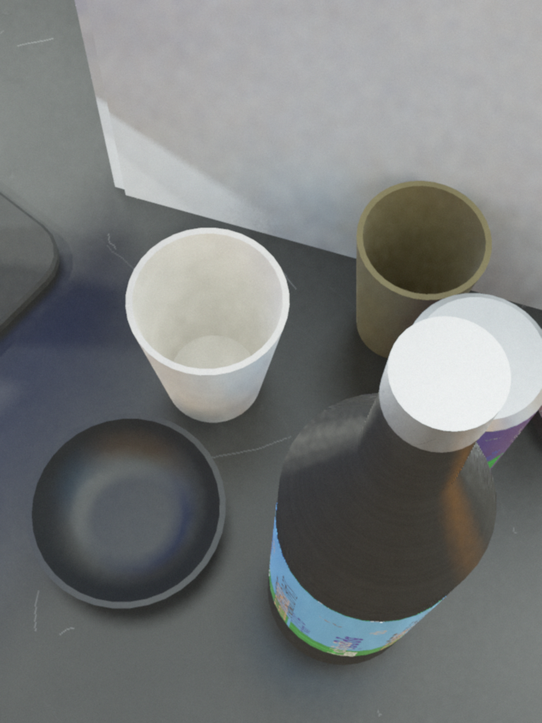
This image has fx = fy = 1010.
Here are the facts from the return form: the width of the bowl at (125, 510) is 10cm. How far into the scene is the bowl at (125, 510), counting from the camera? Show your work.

True size ≈ 10.0 cm, as given
Edge pixels: (26, 510), (225, 510)
Size in pixels = 225 − 26 = 199 px
Depth = focal length × true size / size in pixels = 1010 × 10.0 / 199 = 50.8 cm
